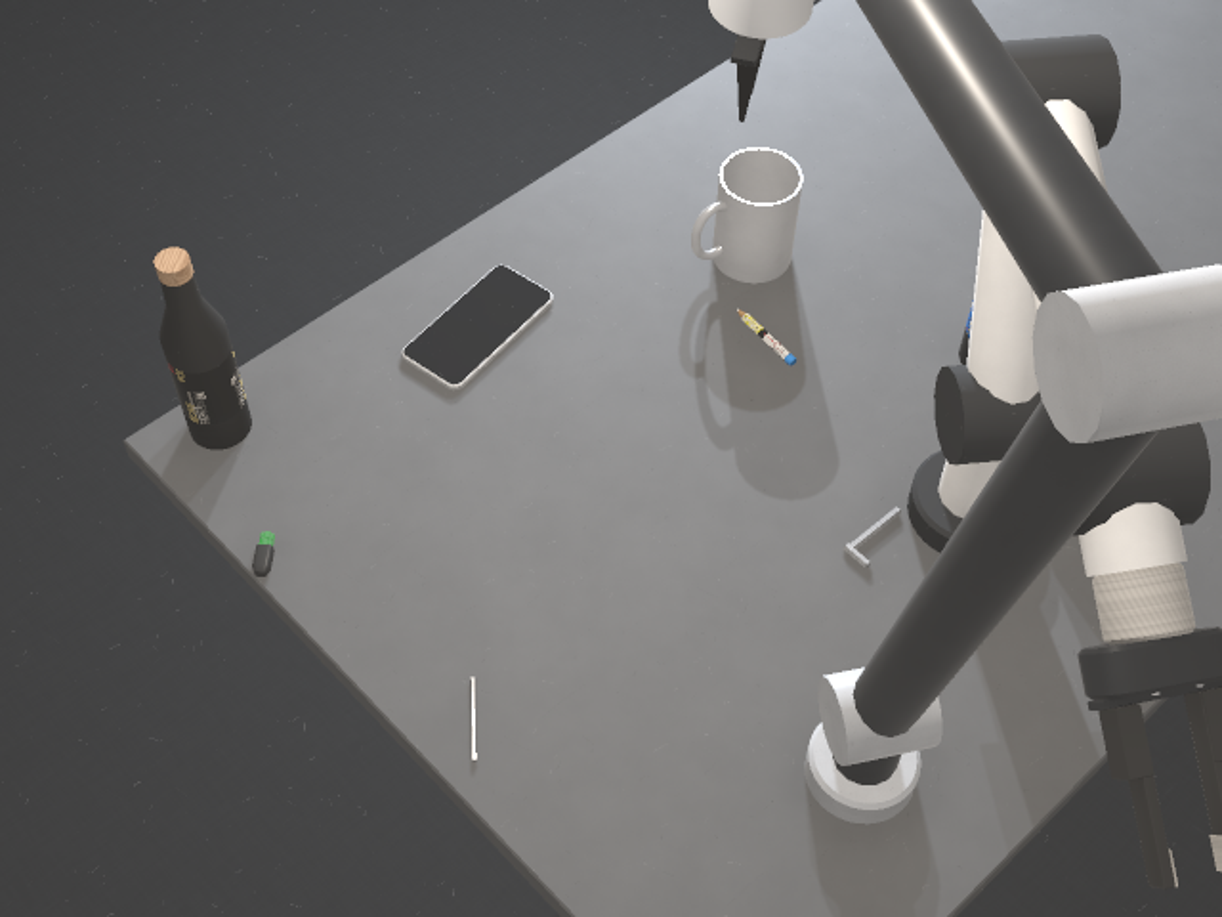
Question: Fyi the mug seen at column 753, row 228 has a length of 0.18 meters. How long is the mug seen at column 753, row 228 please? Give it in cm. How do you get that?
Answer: Actual size = 18.0 cm, as given
Answer: 18.0 cm
